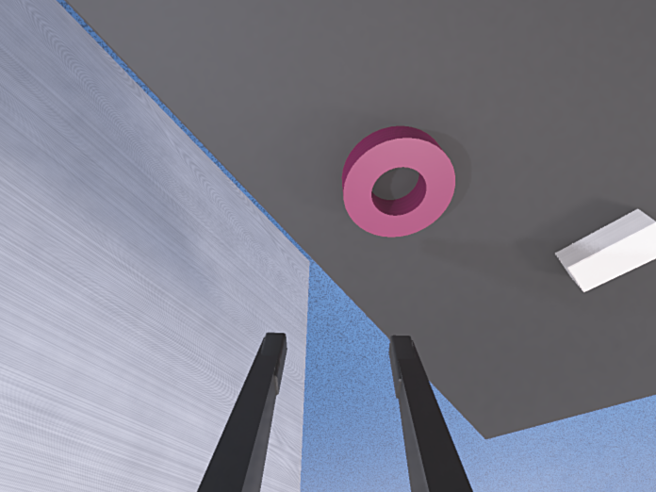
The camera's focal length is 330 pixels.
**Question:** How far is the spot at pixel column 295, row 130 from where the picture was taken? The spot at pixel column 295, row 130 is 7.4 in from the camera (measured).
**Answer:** 7.4 in

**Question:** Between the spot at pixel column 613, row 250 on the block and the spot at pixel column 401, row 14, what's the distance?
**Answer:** 8.1 in

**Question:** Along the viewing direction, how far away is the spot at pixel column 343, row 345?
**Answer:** 51.8 in

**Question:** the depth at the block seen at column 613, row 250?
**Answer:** 8.8 in

